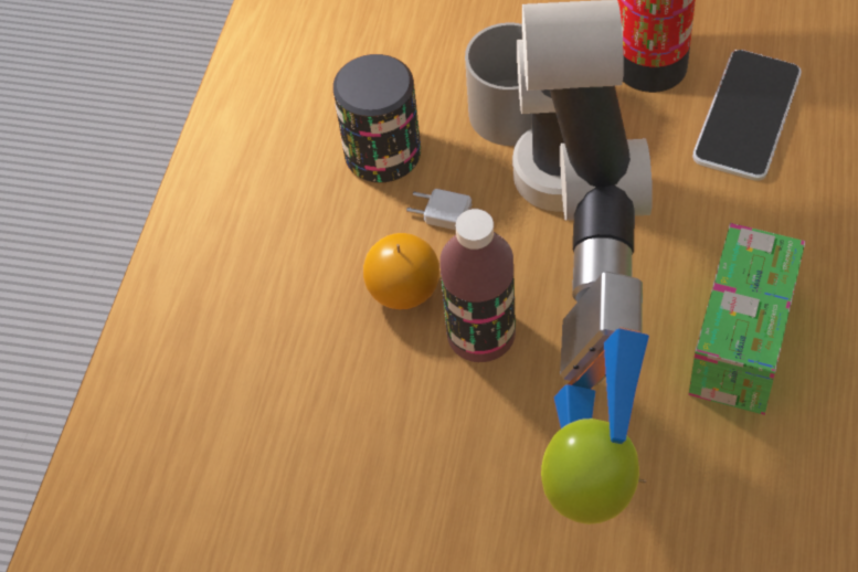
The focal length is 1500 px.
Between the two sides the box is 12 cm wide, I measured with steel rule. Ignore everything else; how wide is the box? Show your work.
Physical span = 12.0 cm (from the question)
There's nothing to calculate: the width is 12.0 cm.
